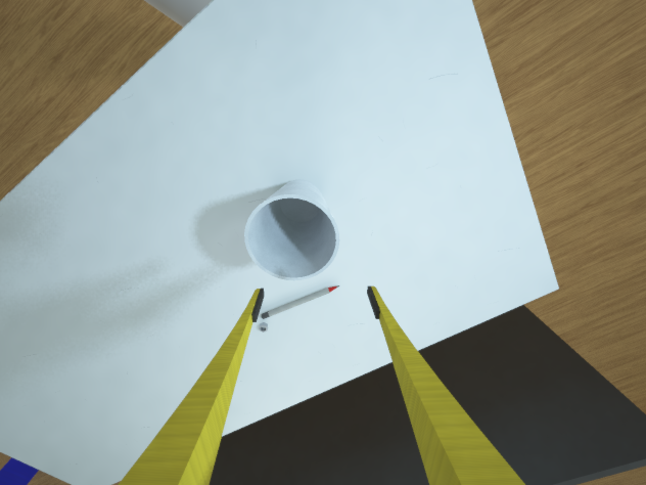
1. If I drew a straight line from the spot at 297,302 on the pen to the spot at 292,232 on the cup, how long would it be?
About 0.122 meters
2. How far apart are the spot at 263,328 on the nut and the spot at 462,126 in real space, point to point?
About 0.377 meters
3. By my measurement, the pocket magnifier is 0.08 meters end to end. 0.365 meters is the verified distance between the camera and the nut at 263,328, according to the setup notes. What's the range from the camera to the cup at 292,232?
About 0.272 meters
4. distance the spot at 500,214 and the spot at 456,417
About 0.298 meters
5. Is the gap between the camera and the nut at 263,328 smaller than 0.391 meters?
Yes
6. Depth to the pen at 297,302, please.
About 0.34 meters
